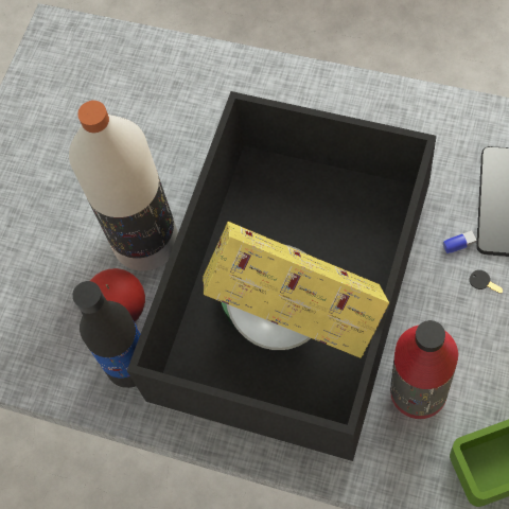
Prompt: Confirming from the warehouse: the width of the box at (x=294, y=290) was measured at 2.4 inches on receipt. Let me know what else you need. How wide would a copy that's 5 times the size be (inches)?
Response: 12 inches.

